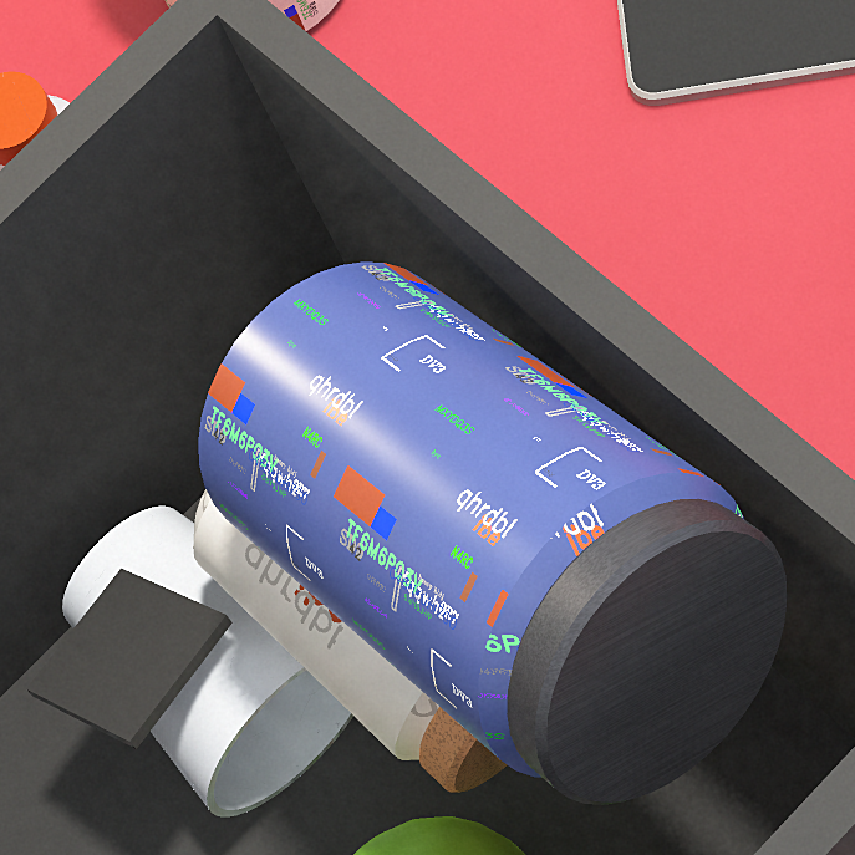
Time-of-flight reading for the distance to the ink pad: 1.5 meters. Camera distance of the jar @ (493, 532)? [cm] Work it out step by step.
Real size: about 8.6 cm
Edges: (393, 665), (584, 391)
Size in pixels = sqrt((584 - 393)^2 + (665 - 391)^2) = 334 px
Focal length: about 2530 px
Distance from the camera = focal length * real size / size in pixels = 2530 * 8.6 / 334 = 65.1 cm
